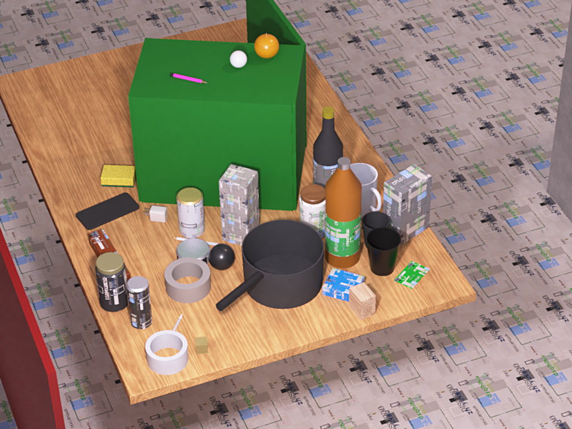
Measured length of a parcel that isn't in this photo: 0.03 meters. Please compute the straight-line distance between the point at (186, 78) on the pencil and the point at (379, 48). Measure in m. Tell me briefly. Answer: Around 2.37 meters, point to point.
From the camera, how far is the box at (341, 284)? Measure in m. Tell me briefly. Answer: It's about 3.73 meters away.
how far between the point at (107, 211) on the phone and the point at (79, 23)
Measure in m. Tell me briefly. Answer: That's roughly 2.43 meters.
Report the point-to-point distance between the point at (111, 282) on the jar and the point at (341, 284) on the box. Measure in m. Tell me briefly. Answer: Just about 0.56 meters.
